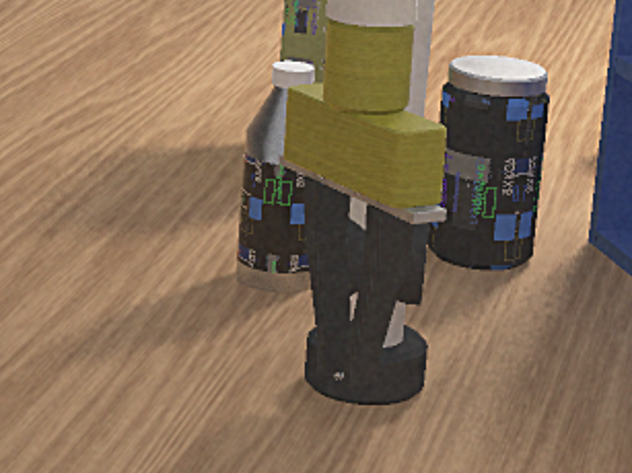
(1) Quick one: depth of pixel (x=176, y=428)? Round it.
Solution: approx. 156cm
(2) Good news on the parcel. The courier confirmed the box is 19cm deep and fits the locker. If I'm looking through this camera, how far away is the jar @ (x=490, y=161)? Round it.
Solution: approx. 187cm
